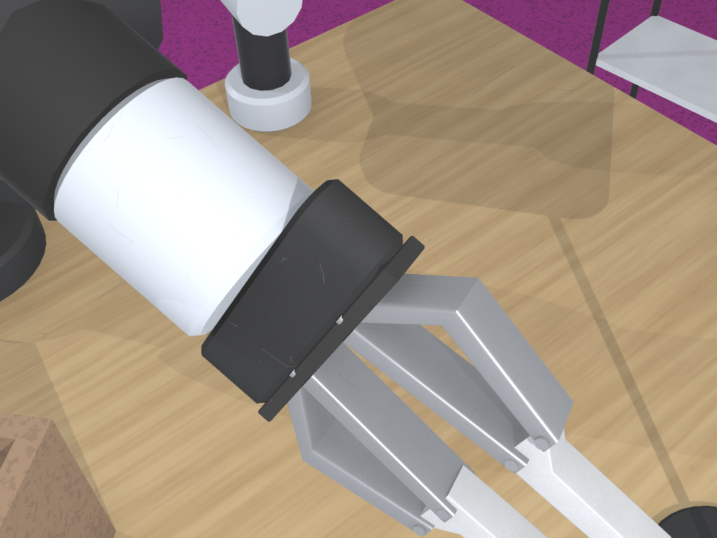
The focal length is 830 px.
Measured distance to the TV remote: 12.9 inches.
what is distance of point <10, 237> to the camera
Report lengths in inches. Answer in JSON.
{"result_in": 23.1}
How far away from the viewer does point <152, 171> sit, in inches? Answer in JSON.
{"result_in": 10}
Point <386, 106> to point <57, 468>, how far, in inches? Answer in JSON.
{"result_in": 17.5}
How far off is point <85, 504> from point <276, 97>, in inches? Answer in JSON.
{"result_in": 14.9}
